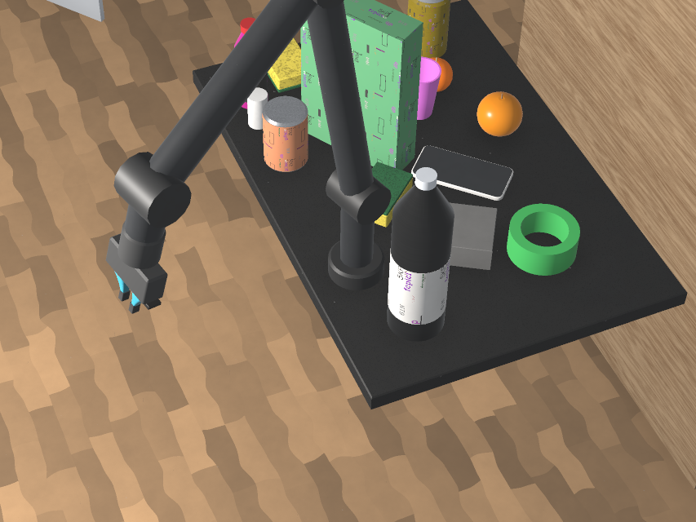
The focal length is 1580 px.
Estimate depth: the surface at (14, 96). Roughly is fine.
3.6 metres
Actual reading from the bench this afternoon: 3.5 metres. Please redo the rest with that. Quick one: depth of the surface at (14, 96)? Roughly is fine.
3.5 metres
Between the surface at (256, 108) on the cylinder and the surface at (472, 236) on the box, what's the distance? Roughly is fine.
0.4 metres
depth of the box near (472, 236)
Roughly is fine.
2.4 metres
